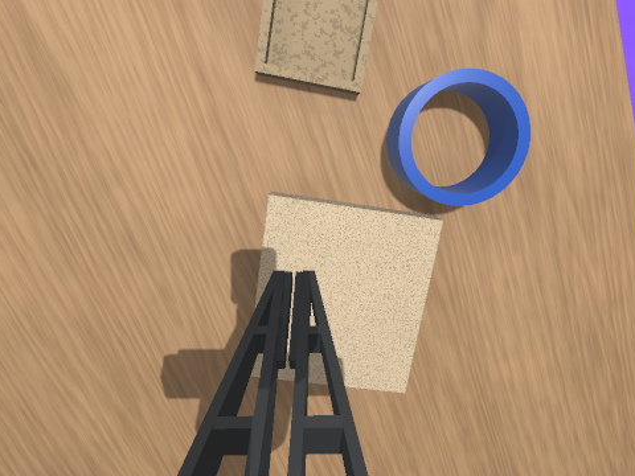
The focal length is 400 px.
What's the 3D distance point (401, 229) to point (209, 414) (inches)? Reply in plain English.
Roughly 10.2 in.
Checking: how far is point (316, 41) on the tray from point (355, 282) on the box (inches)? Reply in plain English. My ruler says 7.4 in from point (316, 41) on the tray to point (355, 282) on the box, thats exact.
From what you told me, 7.4 in.
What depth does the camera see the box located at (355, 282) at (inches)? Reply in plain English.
The camera is 12.9 in from the box located at (355, 282).
